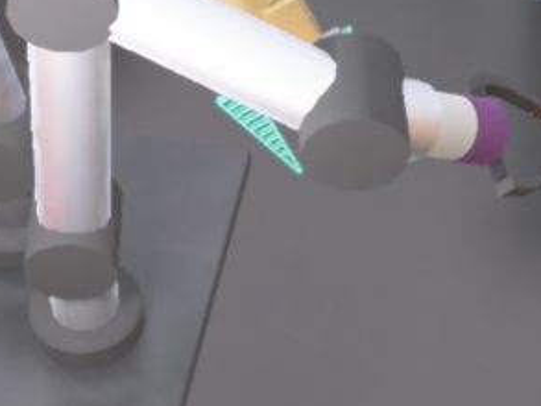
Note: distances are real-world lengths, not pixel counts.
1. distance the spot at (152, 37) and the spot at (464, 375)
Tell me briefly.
roughly 147 centimeters
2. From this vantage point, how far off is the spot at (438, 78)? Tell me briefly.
310 centimeters.
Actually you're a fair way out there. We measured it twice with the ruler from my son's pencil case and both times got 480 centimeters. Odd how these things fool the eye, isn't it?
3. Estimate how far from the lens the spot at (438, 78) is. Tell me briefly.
Based on your figure, 480 centimeters.
